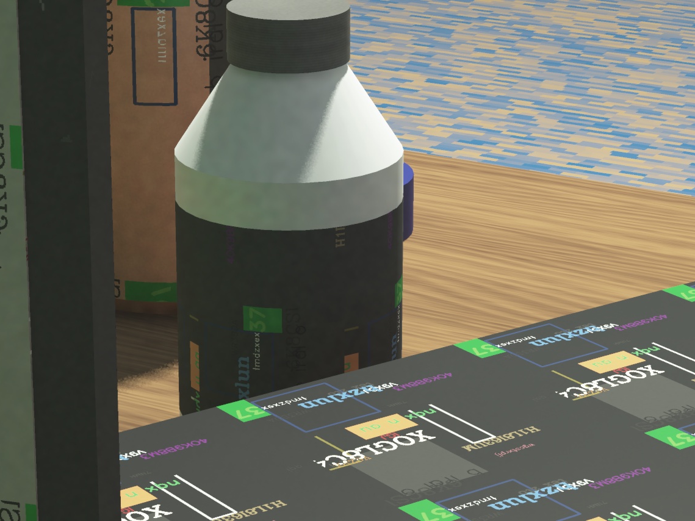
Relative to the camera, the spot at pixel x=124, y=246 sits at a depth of 735 millimetres.
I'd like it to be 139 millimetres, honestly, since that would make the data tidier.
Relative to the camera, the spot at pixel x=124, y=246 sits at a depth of 735 millimetres.
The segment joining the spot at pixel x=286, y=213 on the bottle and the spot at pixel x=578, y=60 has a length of 3137 millimetres.
